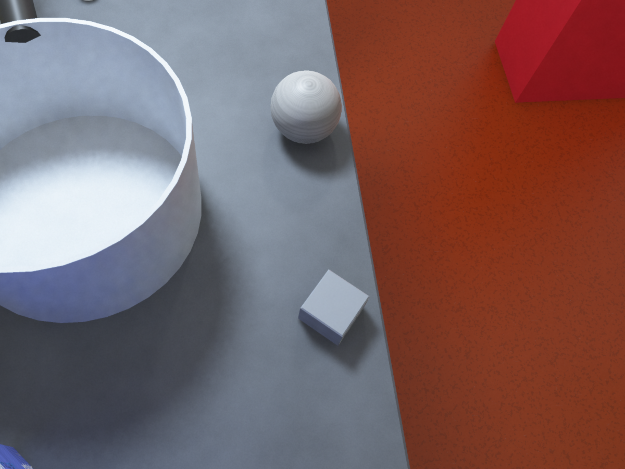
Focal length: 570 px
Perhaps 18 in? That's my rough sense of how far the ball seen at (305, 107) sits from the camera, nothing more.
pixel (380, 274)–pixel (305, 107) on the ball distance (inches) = 36.9
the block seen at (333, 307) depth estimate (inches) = 14.3
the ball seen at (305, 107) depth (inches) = 15.7
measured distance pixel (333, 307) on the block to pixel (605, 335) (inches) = 45.3
